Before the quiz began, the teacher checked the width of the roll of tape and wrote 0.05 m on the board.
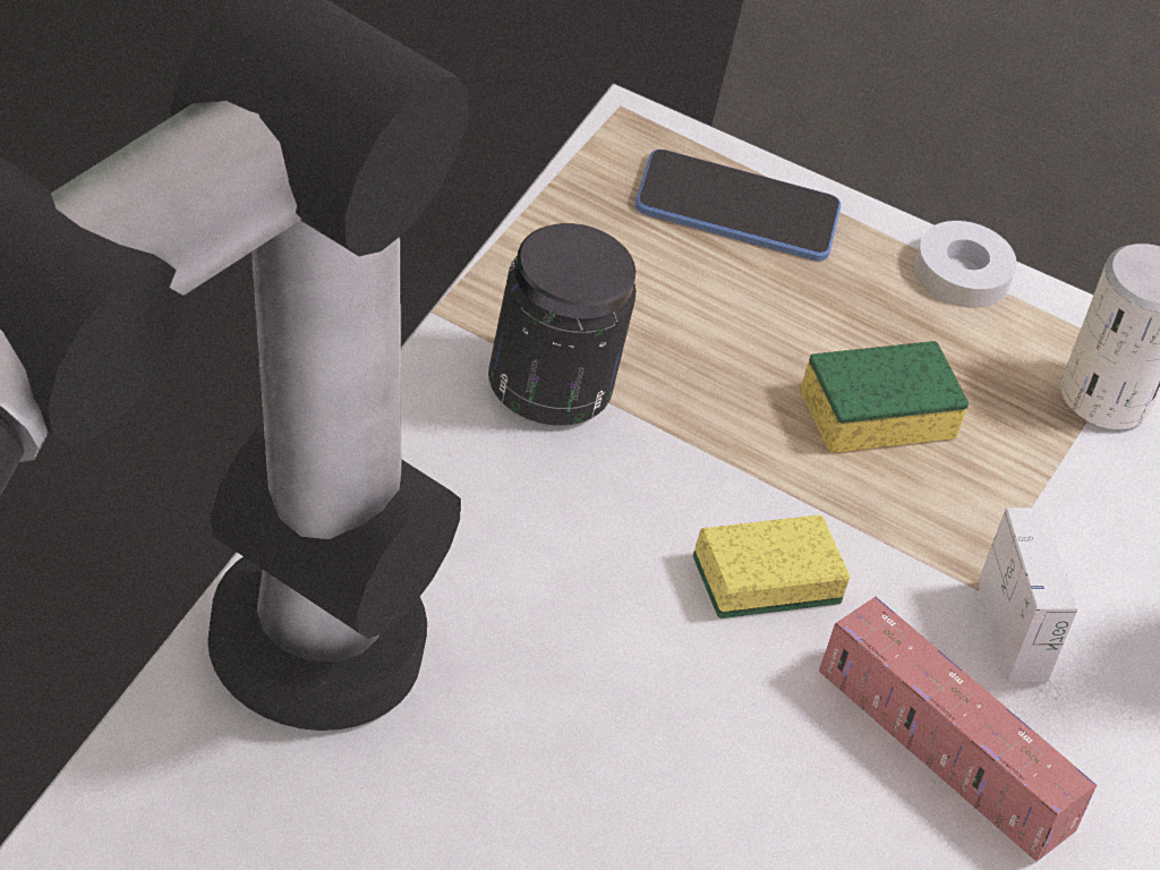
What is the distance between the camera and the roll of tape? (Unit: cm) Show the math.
Actual size = 5.0 cm (given)
Edges: (919, 249), (1010, 279)
Size in the image = √((1010 - 919)² + (279 - 249)²) = 96 px
Focal length ≈ 3260 px
Depth = focal length · actual size / size in the image = 3260 · 5.0 / 96 = 169.8 cm
